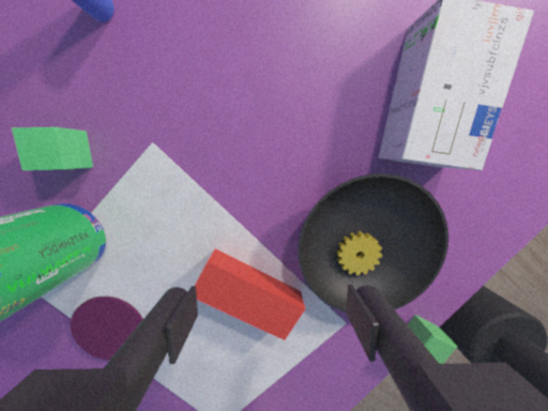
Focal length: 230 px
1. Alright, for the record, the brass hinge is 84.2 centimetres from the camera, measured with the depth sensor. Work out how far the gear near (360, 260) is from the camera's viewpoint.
25.1 centimetres
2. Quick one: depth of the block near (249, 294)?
23.5 centimetres
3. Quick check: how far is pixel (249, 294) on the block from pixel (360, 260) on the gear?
12.3 centimetres
